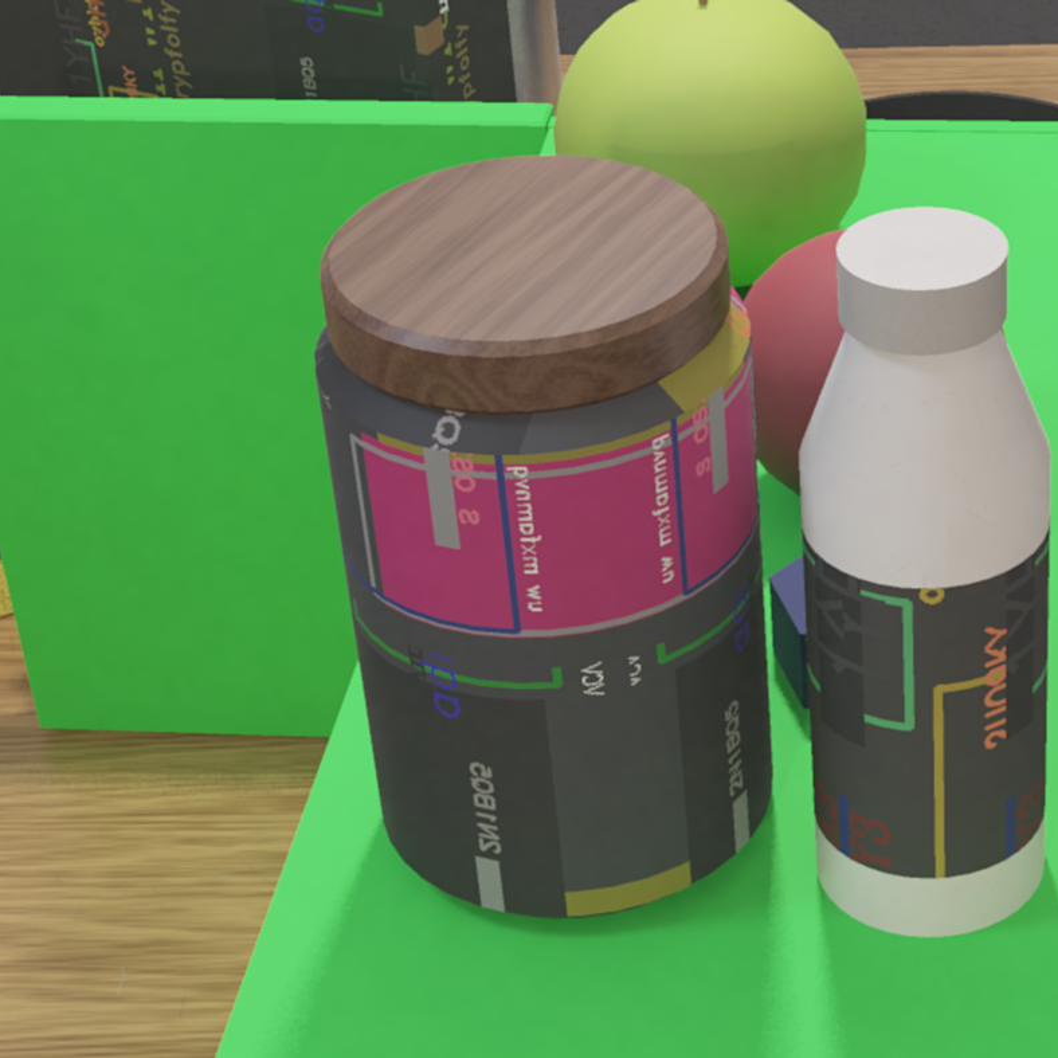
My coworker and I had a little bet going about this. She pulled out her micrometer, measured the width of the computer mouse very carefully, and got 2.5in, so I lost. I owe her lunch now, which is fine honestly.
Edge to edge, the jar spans 3.1in.
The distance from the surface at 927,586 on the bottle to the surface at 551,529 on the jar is 2.7in.
